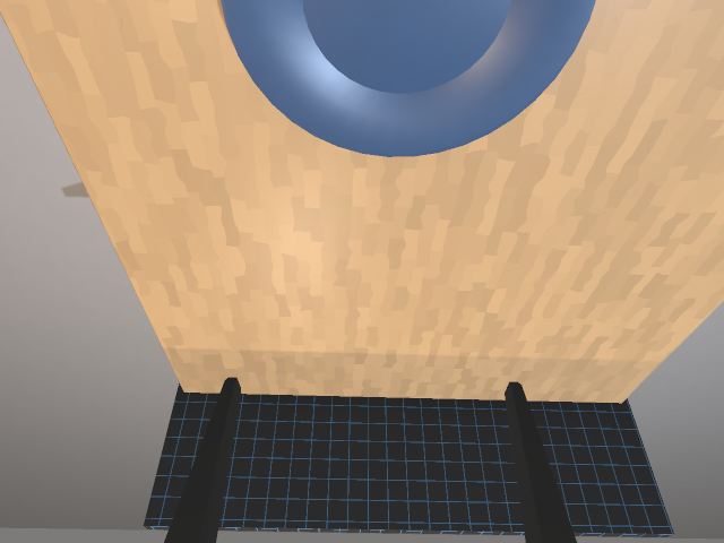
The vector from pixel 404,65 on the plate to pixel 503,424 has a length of 605 mm.
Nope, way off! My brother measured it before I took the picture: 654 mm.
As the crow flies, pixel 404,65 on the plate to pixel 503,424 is 654 mm.
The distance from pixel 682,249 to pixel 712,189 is 92 mm.
